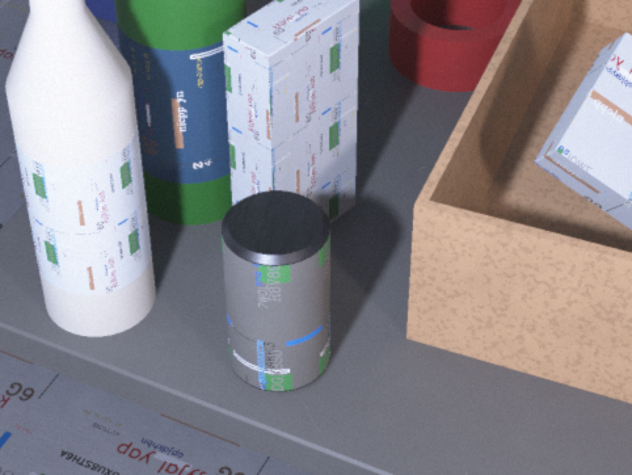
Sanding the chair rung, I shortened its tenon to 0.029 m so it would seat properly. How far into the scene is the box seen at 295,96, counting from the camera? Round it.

0.96 m.

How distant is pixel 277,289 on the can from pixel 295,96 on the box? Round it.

0.14 m.

